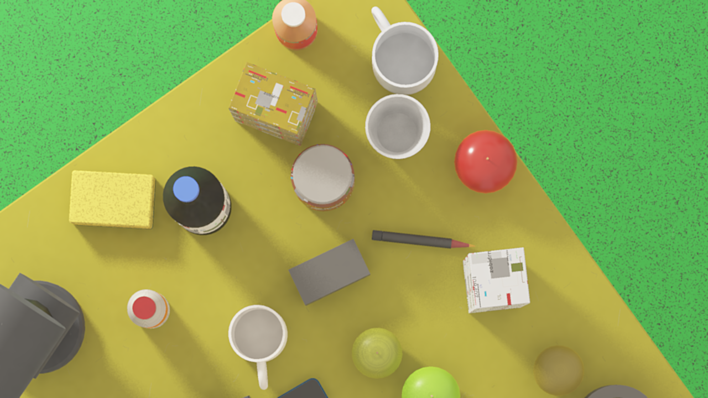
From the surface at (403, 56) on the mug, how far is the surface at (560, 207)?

Just about 0.85 metres.

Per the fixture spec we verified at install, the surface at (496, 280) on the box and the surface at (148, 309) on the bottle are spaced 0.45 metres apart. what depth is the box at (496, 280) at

2.92 metres.

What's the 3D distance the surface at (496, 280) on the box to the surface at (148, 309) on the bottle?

It's 0.45 metres, as stated.

